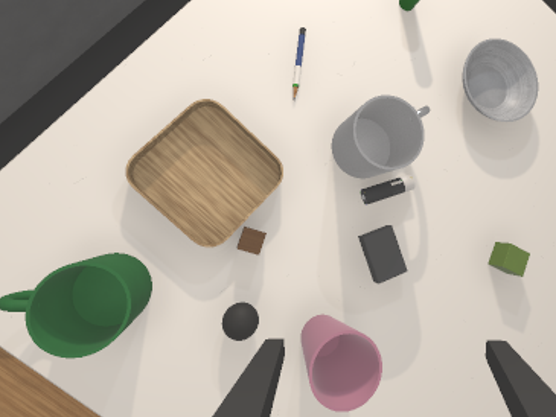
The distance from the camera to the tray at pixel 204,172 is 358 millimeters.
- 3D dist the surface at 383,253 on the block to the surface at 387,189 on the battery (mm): 59
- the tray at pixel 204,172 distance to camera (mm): 358
